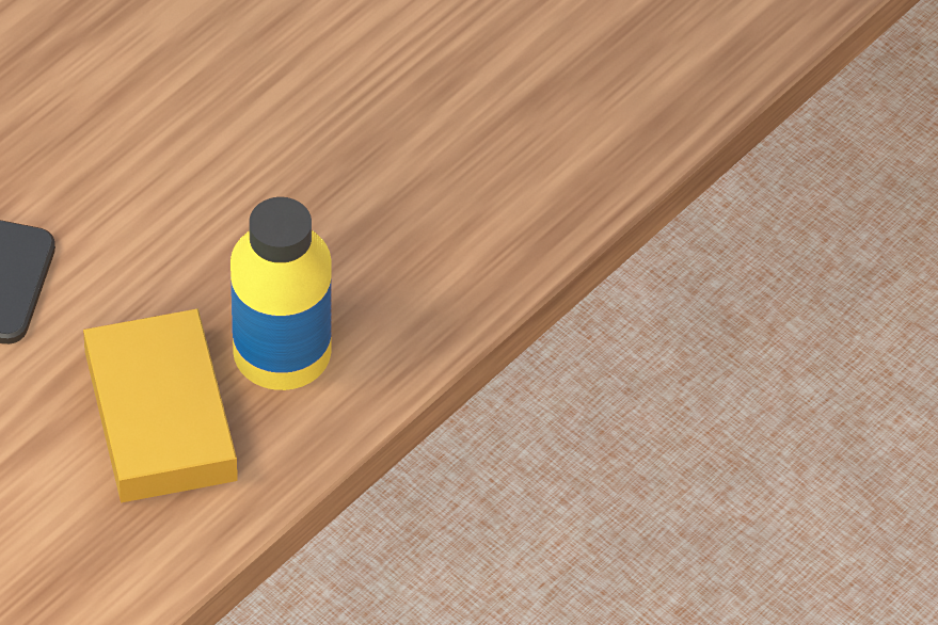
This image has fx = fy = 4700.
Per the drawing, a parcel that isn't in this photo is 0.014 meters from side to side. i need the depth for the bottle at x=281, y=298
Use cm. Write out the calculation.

True size ≈ 4.8 cm
Opposite edges: (232, 293), (331, 293)
Size in the image = 331 - 232 = 99 px
Depth = focal length × true size / size in the image = 4700 × 4.8 / 99 = 227.9 cm
